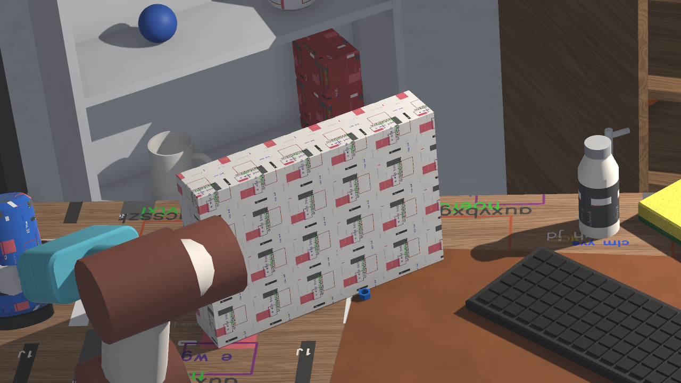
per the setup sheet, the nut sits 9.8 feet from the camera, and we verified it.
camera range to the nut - 9.8 feet
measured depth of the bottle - 9.8 feet
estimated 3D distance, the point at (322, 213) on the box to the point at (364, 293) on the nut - 0.5 feet
